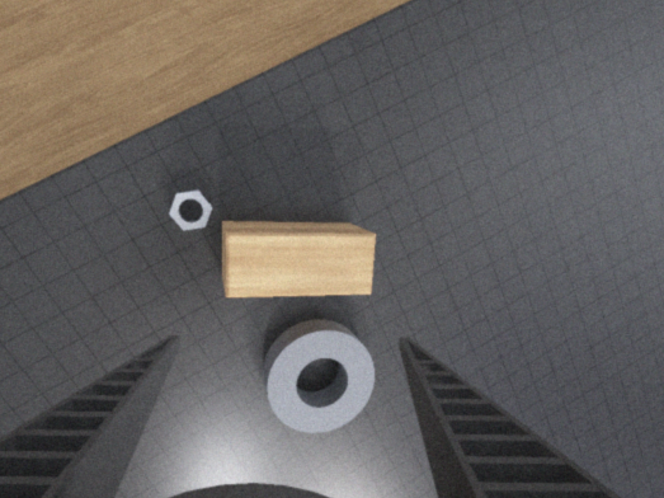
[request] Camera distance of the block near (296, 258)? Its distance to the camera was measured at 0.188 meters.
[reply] 0.188 meters.
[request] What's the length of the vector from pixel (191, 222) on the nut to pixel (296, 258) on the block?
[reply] About 0.054 meters.
